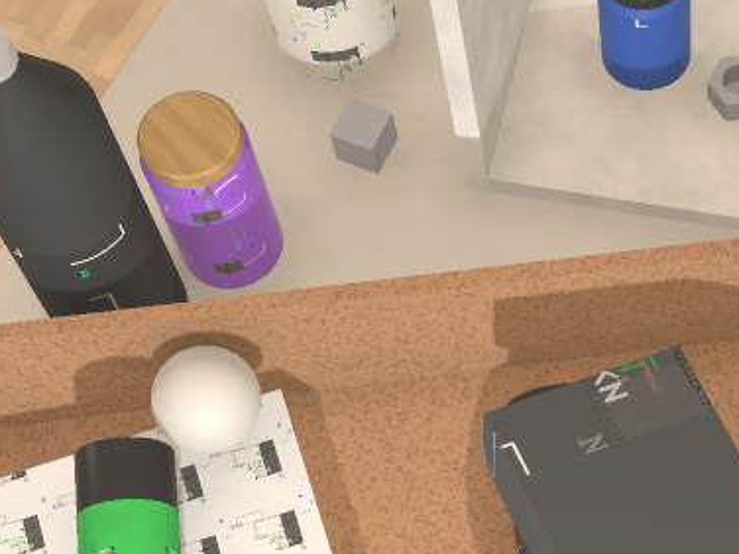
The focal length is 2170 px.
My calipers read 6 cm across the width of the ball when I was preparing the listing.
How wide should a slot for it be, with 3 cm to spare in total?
9 cm.
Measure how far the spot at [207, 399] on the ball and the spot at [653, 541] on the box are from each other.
Approximately 27 cm.
